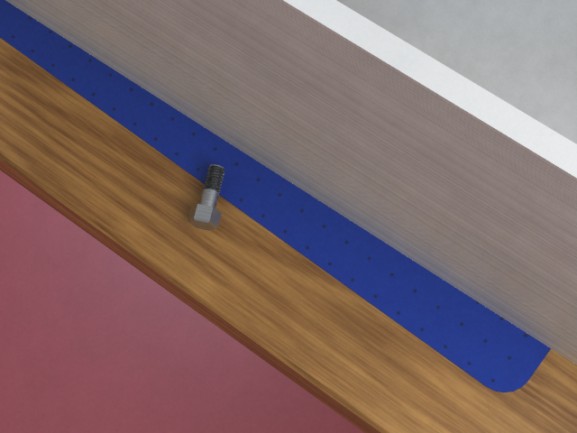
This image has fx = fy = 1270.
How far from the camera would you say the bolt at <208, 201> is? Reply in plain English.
0.574 m from the camera.
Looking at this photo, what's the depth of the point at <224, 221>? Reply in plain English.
Around 0.582 m.
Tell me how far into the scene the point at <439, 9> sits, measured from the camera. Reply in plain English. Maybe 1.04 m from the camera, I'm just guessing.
Depth: 0.613 m.
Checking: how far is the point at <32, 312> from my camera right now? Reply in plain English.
It's about 1.298 m away.
